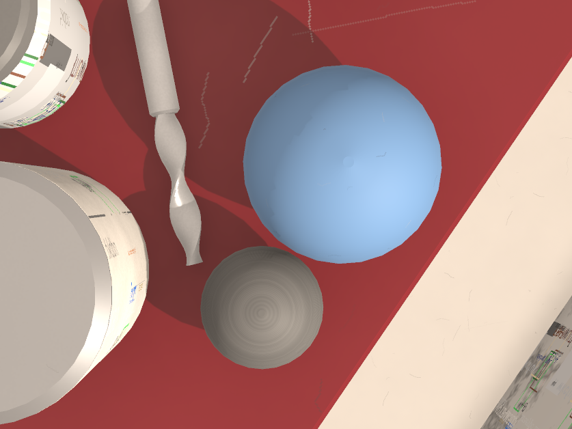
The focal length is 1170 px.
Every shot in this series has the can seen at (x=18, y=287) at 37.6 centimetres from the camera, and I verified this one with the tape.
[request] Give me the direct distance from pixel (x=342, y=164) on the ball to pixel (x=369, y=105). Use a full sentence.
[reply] Taking depth into account, pixel (x=342, y=164) on the ball and pixel (x=369, y=105) are 2.6 centimetres apart.
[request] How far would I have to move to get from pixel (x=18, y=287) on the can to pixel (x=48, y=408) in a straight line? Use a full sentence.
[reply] Pixel (x=18, y=287) on the can and pixel (x=48, y=408) are 14.6 centimetres apart.
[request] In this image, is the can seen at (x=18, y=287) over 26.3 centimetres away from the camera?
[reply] Yep.
